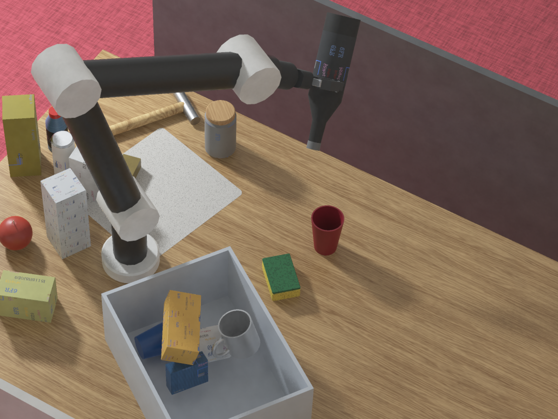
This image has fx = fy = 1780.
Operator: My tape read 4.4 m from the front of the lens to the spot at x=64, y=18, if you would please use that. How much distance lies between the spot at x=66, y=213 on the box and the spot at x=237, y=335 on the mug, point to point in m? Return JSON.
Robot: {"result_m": 0.38}
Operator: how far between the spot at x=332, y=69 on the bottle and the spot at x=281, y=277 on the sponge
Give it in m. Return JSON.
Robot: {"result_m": 0.39}
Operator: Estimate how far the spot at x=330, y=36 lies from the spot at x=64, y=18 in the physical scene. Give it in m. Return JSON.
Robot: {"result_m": 1.4}
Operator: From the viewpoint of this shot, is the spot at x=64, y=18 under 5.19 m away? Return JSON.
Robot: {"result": true}
